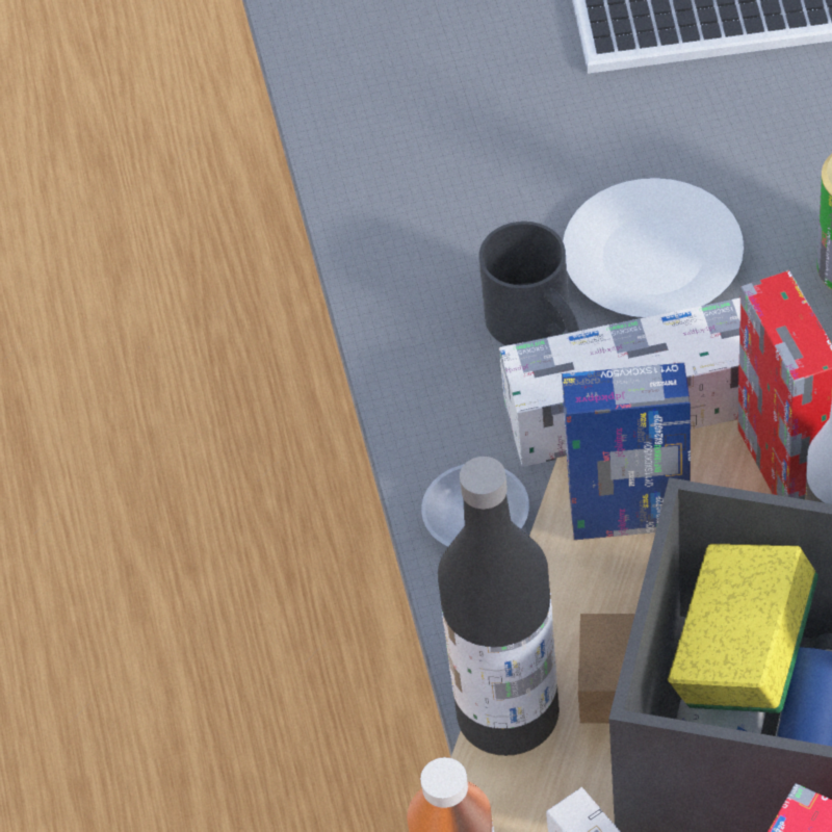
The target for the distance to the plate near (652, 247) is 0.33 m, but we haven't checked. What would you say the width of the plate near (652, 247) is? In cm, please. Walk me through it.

Depth ~ 232.9 cm
Endpoints: (567, 263), (739, 228)
Apparent size = sqrt((739 - 567)**2 + (263 - 228)**2) = 176 px
Focal length ~ 2820 px
Actual size = depth * apparent size / focal length = 232.9 * 176 / 2820 = 14.5 cm
